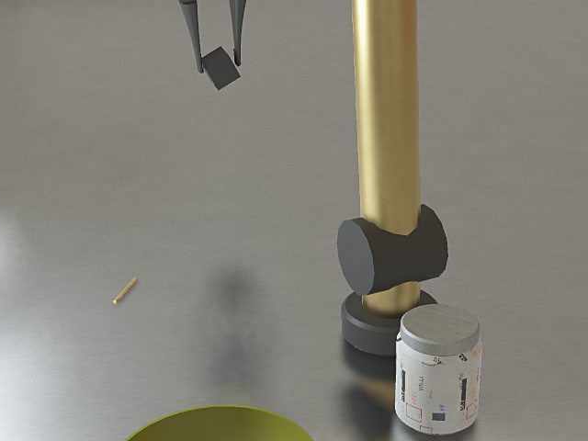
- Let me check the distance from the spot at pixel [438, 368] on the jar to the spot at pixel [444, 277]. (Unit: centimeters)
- The distance is about 33 centimetres.
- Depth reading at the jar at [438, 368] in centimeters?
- Maybe 78 centimetres.
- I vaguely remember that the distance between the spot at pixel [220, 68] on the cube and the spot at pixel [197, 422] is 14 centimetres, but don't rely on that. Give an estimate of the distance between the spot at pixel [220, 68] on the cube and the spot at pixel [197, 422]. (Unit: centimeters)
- It comes to 67 centimetres.
